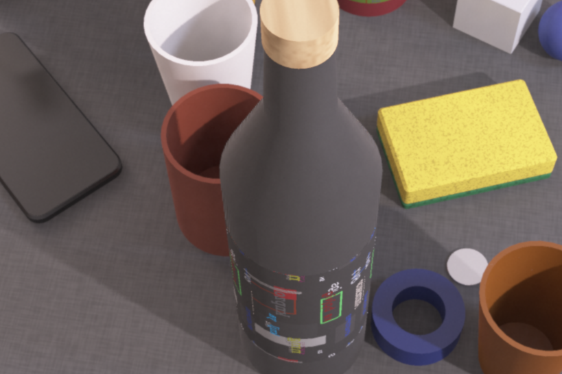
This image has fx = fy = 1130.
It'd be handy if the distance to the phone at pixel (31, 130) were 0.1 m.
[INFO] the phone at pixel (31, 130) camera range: 0.76 m.
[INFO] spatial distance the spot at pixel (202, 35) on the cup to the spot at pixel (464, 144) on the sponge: 0.18 m.
